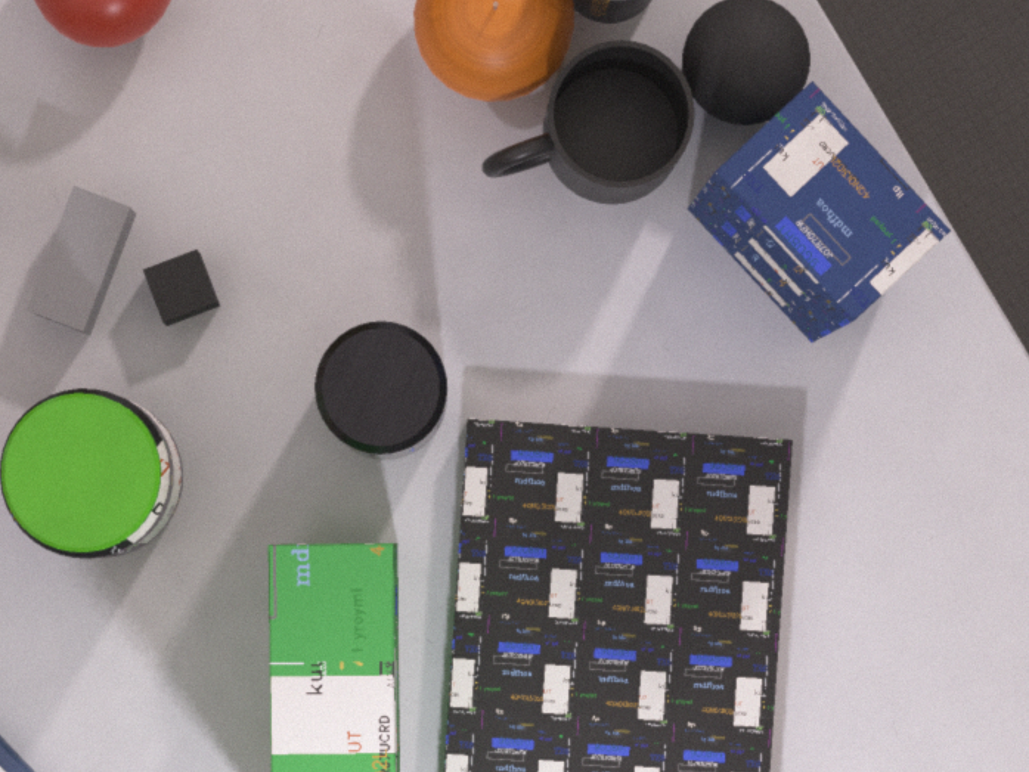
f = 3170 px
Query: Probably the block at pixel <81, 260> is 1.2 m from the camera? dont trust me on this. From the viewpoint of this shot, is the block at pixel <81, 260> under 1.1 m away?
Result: Nope.
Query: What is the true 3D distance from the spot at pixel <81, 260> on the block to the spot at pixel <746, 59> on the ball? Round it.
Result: Somewhere around 0.4 m.
